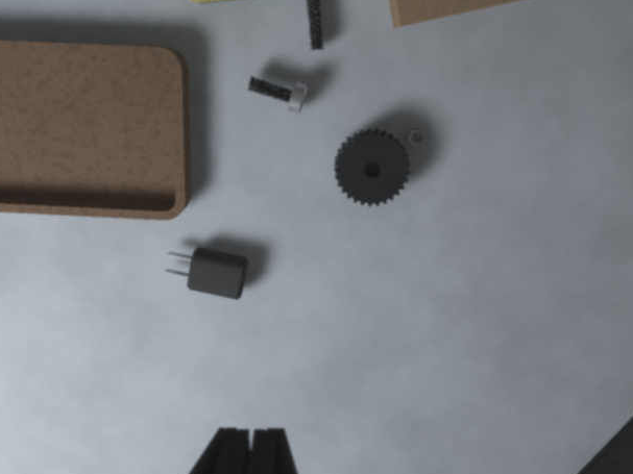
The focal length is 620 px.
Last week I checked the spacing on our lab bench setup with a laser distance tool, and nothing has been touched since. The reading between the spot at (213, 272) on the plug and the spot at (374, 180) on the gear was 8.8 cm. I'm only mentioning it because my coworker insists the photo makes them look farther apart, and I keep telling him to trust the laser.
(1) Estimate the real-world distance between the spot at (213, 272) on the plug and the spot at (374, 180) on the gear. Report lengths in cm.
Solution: 8.8
